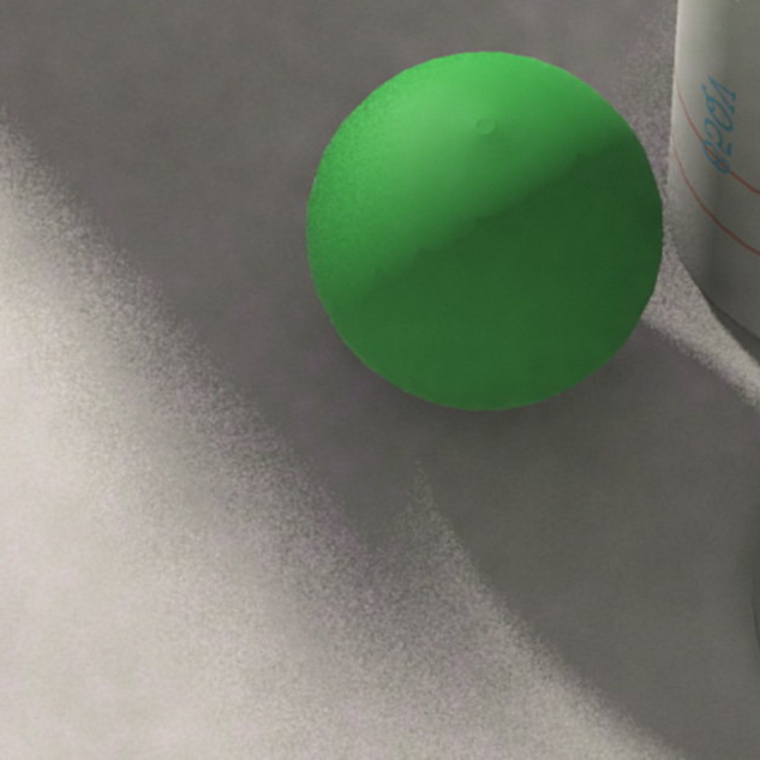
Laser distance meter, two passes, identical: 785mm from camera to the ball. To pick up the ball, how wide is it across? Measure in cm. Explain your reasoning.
Depth = 78.5 cm (from the question)
Endpoints: (359, 358), (611, 106)
Size in pixels = √((611 - 359)² + (358 - 106)²) = 356 px
Focal length ≈ 4270 px
Actual size = depth · size in pixels / focal length = 78.5 · 356 / 4270 = 6.5 cm
